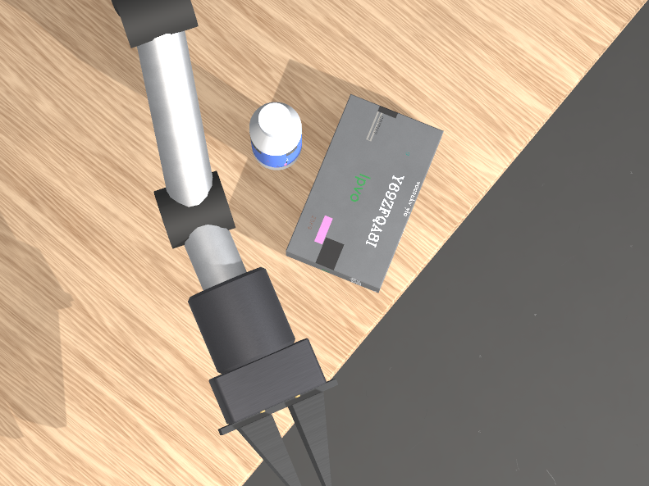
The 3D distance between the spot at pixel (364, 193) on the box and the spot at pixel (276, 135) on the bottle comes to 13 centimeters.
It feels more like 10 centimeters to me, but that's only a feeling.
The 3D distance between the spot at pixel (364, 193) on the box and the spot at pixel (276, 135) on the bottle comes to 13 centimeters.
